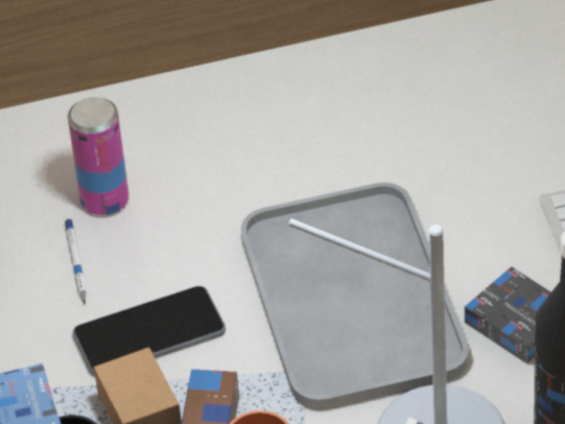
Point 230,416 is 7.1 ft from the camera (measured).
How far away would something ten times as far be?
71 ft.
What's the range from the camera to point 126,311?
7.4 ft.
